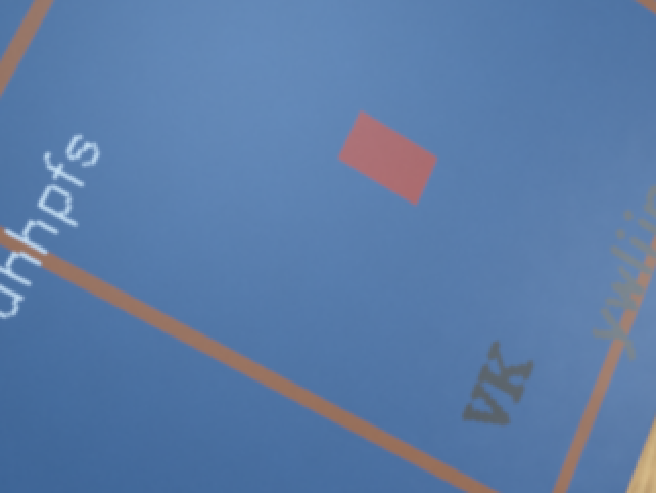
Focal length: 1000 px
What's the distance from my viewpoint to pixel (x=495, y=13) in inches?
The depth is 9 inches.
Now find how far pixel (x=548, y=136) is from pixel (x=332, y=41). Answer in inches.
Roughly 2.1 inches.
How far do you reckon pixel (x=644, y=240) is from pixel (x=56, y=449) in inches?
Close to 5.5 inches.
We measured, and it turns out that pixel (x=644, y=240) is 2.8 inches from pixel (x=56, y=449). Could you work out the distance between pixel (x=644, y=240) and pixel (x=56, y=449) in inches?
2.8 inches
